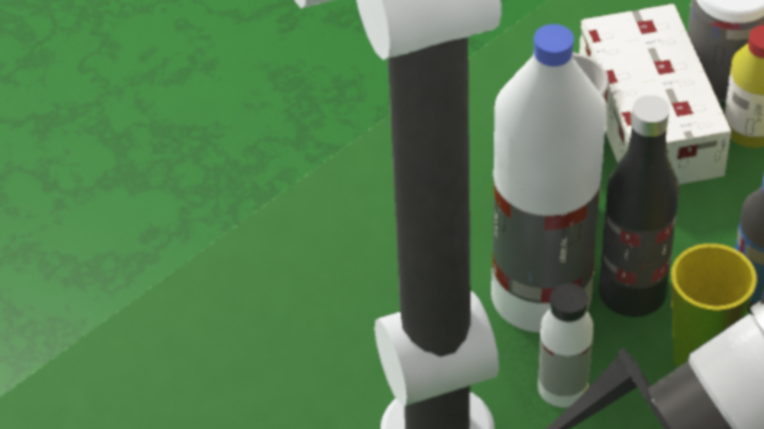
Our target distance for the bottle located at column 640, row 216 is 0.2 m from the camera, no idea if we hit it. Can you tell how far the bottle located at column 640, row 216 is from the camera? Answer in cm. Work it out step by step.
Physical size ~ 5.7 cm
Opposite edges: (607, 202), (676, 209)
Size in the image = sqrt((676 - 607)**2 + (209 - 202)**2) = 69 px
Focal length ~ 2100 px
Depth = focal length * physical size / size in the image = 2100 * 5.7 / 69 = 173.5 cm
